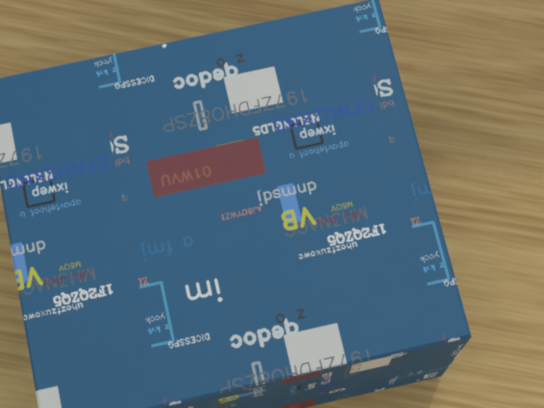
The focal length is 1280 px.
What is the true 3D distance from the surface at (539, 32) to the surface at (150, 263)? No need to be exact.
19cm

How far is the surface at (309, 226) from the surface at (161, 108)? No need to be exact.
6cm

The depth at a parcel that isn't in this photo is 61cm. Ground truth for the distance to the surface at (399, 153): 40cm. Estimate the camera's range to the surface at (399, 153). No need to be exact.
40cm

